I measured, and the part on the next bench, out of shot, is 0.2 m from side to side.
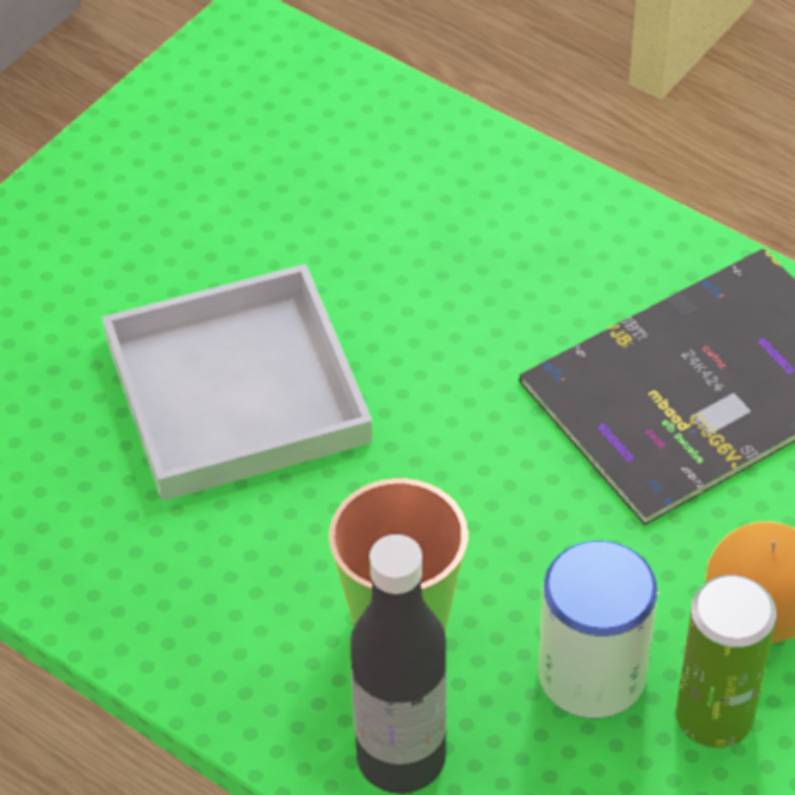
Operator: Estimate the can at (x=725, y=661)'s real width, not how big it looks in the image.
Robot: 0.05 m.
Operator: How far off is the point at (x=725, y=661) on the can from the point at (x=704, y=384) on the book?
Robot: 0.32 m.
